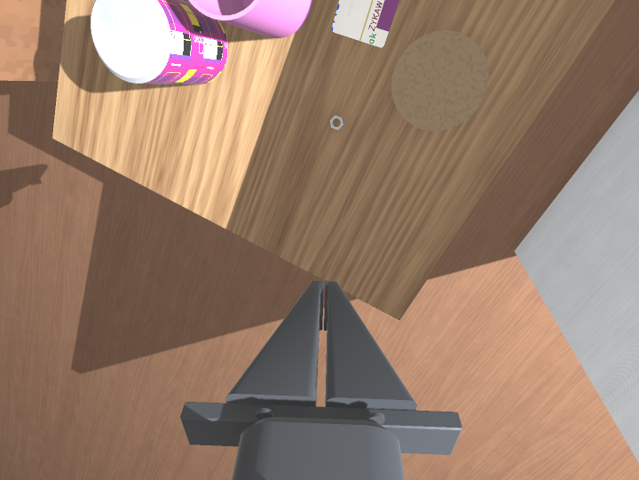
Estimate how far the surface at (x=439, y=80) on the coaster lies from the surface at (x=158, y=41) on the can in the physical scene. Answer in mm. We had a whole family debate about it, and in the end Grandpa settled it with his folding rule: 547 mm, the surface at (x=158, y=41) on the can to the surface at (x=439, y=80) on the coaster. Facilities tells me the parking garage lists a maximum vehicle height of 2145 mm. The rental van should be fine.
547 mm.
